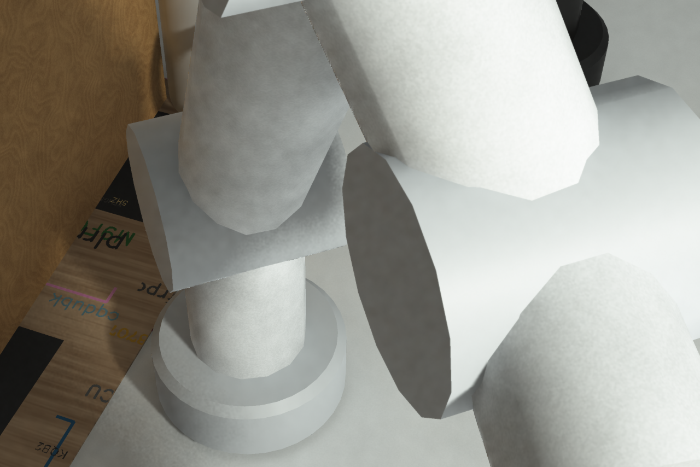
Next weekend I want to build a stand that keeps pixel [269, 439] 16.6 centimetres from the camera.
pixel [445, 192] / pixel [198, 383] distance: 29.1 centimetres
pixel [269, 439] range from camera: 53.4 centimetres
